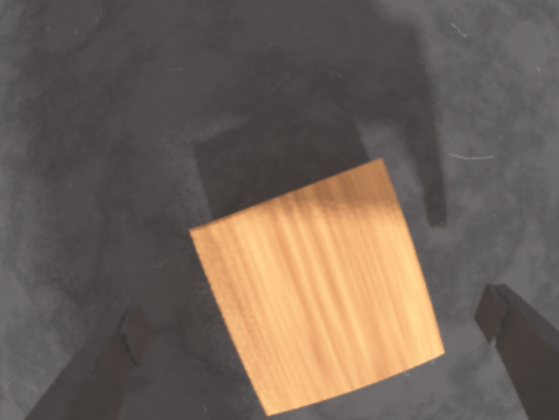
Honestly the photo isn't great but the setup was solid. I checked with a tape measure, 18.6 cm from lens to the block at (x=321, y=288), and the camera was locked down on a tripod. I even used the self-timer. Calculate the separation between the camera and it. That's given as 18.6 cm.
